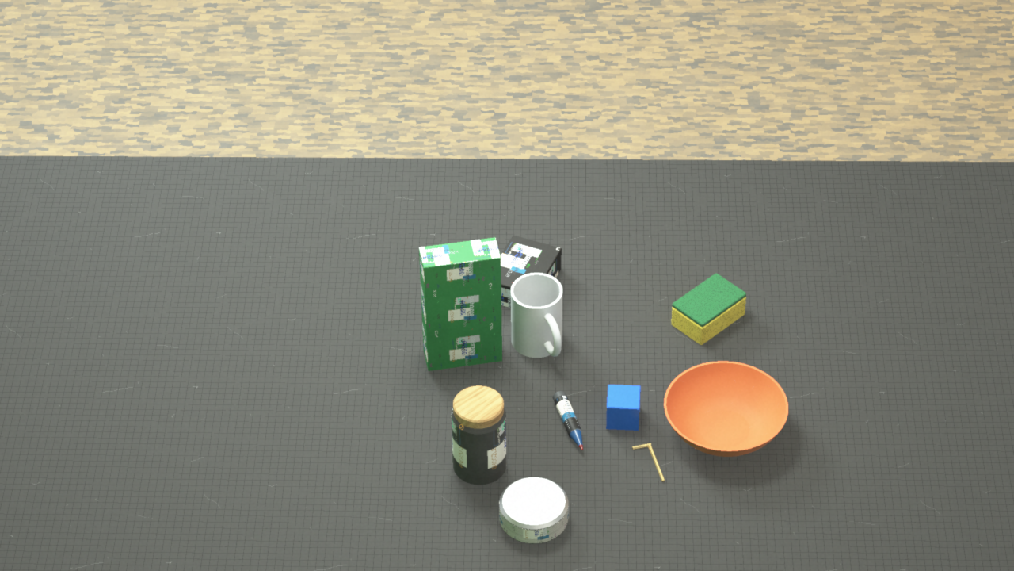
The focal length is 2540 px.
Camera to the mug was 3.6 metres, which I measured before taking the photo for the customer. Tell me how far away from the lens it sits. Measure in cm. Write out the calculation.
Distance from the camera = 360.0 cm (your figure)
Answer: 360.0 cm
